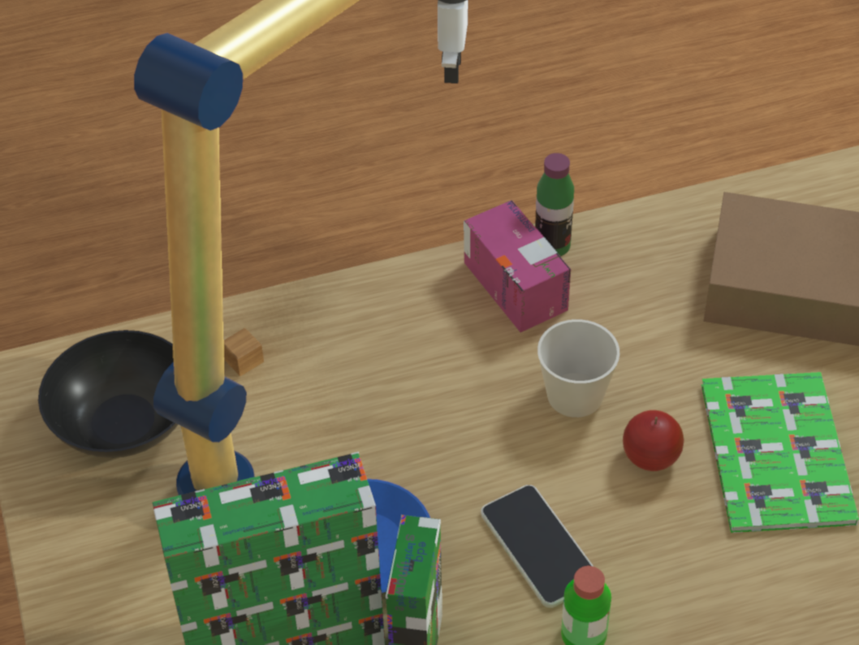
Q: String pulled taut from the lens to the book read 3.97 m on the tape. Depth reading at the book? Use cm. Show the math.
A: Distance from the camera ~ 397.0 cm (as stated)
No estimate is needed, so the answer is 397.0 cm.
